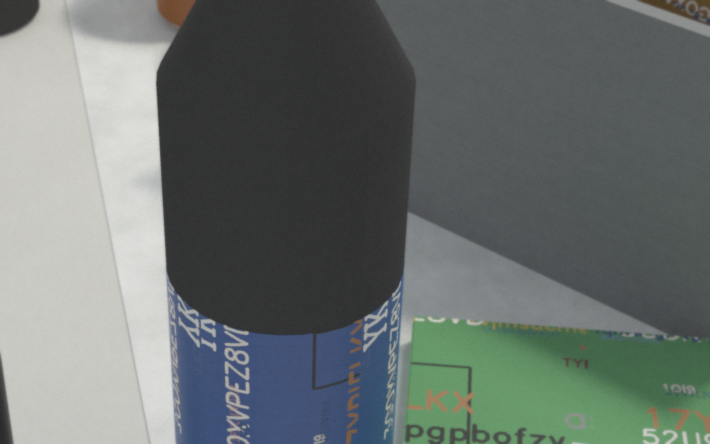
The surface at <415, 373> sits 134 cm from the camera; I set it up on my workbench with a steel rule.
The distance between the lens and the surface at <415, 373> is 134 cm.
